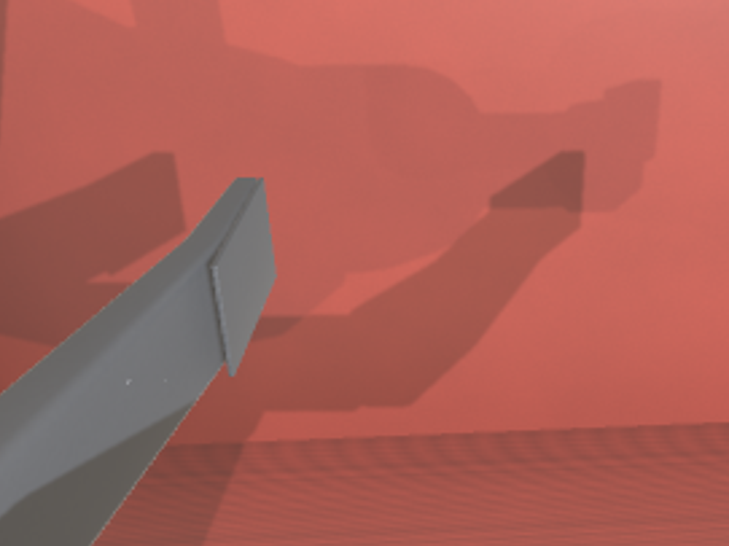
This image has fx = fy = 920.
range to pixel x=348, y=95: 18.9cm.
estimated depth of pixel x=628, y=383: 22.6cm.
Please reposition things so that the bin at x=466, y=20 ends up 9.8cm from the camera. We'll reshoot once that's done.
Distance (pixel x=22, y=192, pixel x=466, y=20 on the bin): 10.4cm.
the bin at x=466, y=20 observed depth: 17.6cm.
